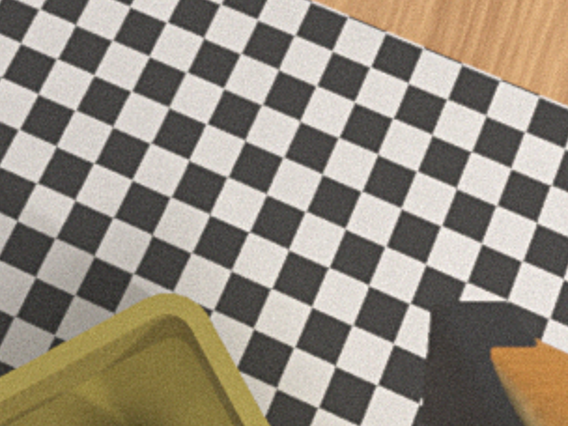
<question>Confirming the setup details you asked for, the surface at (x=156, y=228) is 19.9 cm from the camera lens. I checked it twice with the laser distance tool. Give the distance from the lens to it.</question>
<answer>19.9 cm.</answer>
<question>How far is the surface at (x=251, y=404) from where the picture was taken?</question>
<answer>16.5 cm.</answer>
